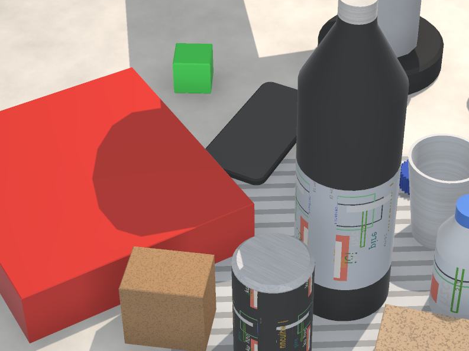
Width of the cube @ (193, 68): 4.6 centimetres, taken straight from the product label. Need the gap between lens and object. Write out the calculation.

Actual size = 4.6 cm, as given
Opposite edges: (172, 68), (213, 68)
Size in pixels = 213 - 172 = 41 px
Focal length ≈ 1140 px
Distance = focal length * actual size / size in pixels = 1140 * 4.6 / 41 = 127.9 cm
